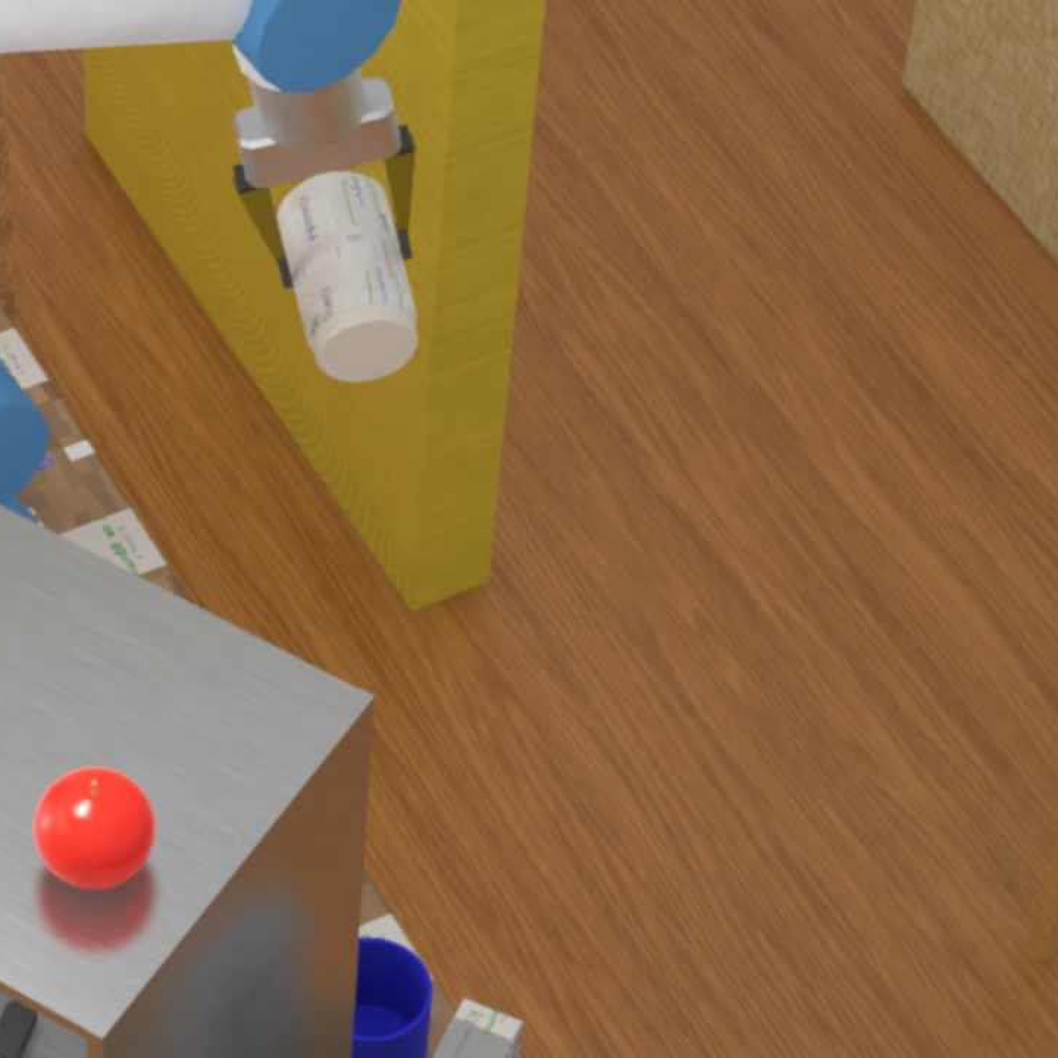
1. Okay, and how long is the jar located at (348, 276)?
Somewhere around 0.15 m.
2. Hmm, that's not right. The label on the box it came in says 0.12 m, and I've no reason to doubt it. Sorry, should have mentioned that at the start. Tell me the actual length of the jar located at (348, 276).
It's 0.12 m long.
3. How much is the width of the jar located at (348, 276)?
0.06 m wide.
